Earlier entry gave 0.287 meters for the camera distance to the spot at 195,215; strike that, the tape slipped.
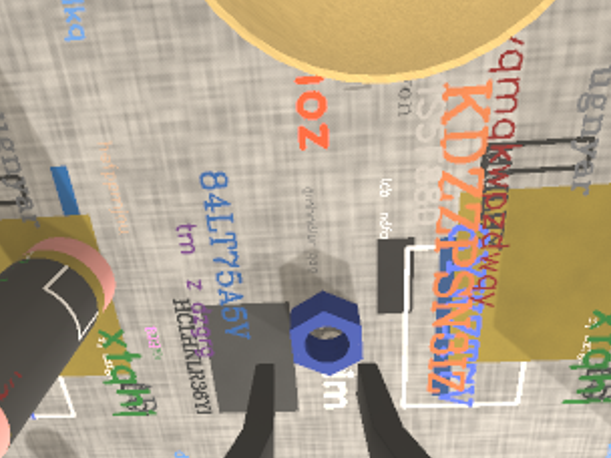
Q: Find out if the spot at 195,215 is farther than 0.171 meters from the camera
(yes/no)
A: yes
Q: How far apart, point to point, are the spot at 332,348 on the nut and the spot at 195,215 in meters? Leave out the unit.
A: 0.109
